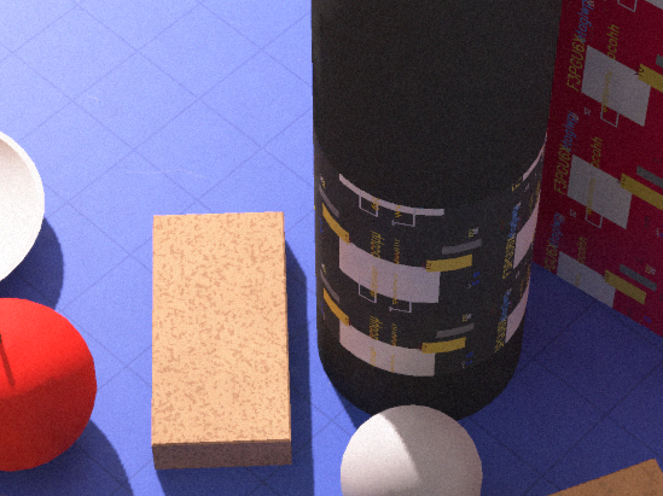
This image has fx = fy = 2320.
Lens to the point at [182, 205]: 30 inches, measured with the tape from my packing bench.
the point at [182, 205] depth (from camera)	30 inches
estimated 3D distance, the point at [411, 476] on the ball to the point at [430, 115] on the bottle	4.8 inches
